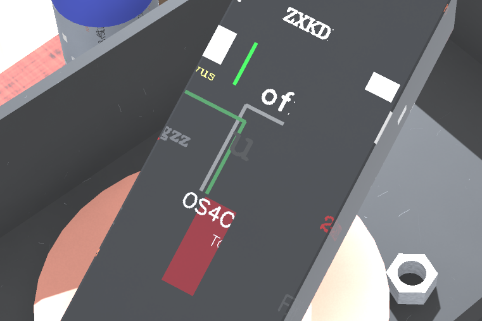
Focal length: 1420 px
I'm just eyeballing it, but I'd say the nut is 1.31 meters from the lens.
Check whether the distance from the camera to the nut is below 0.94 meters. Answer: Yep.
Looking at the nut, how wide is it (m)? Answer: 0.02 meters.
